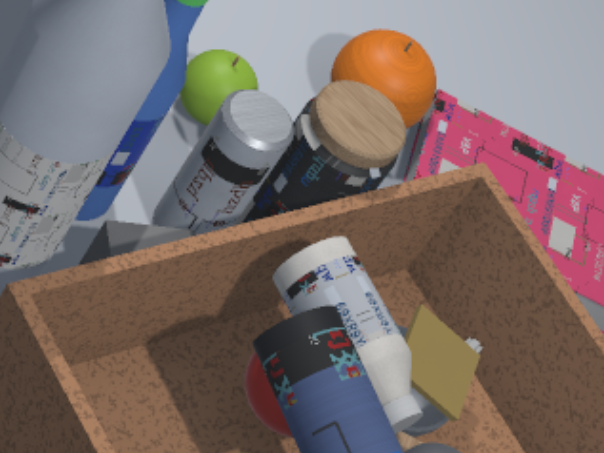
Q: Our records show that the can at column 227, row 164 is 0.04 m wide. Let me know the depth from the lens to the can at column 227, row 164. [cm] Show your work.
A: True size = 4.0 cm, as given
Edge pixels: (194, 149), (257, 189)
Size in pixels = √((257 - 194)² + (189 - 149)²) = 75 px
Focal length ≈ 1950 px
Distance from the camera = focal length · true size / size in pixels = 1950 · 4.0 / 75 = 104.0 cm
